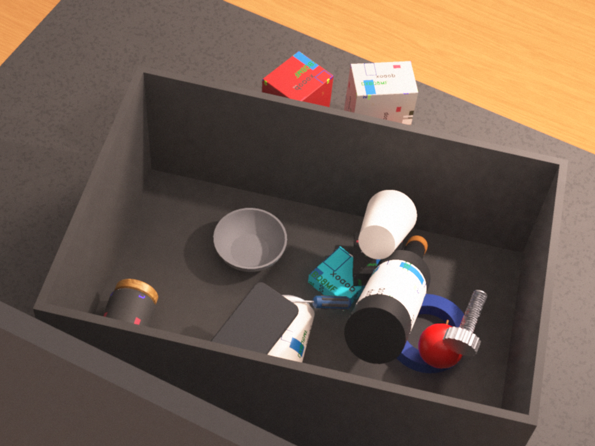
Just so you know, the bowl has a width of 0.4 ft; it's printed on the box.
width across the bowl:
0.4 ft.
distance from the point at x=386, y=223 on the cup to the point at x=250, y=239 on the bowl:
1 ft.
